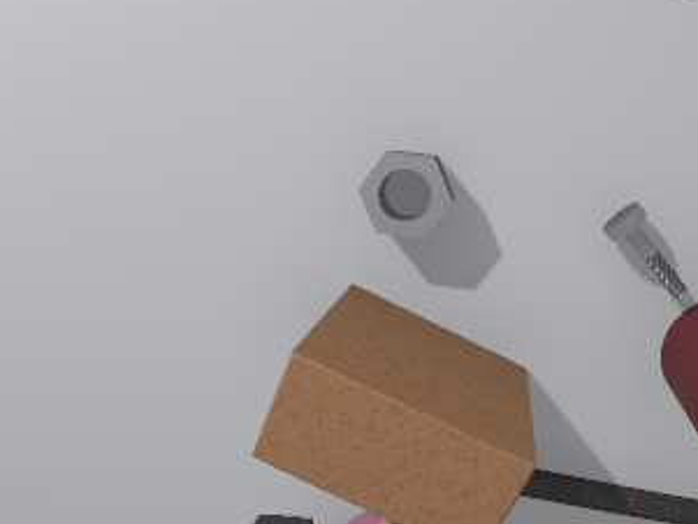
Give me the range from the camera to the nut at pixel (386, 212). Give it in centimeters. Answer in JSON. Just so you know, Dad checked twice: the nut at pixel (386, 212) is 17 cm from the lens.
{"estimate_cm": 17}
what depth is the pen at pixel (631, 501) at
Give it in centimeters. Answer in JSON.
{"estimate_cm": 17.2}
